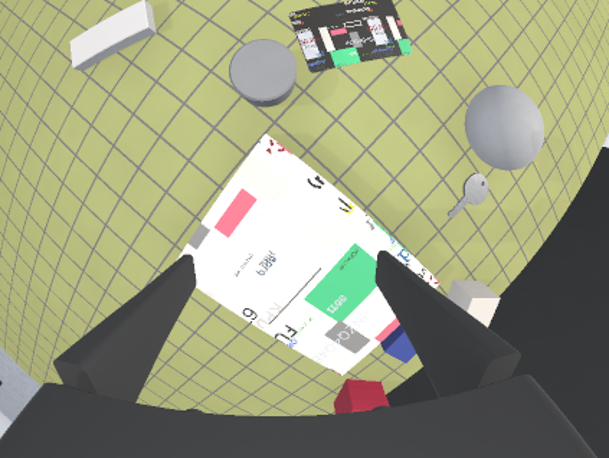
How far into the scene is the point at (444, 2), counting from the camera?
About 17.2 cm.

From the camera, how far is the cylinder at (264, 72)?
About 15.8 cm.

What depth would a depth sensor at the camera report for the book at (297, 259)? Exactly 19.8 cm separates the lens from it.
19.8 cm.

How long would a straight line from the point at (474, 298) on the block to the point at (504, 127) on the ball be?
About 14.1 cm.

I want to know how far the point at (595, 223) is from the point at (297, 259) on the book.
About 72.5 cm.

